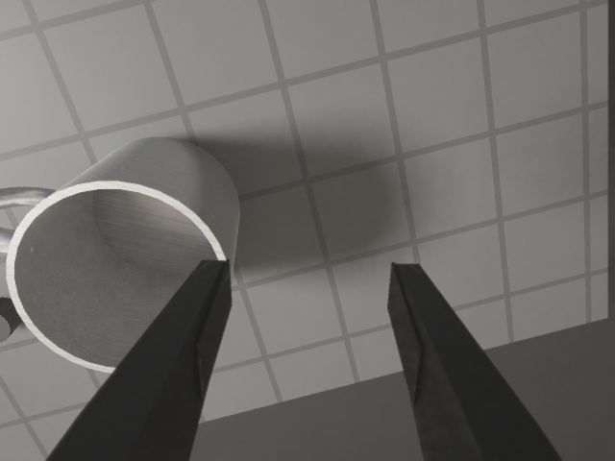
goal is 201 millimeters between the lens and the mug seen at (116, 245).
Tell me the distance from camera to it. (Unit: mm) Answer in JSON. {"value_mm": 279}
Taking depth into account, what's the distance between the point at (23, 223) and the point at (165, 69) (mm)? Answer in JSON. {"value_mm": 115}
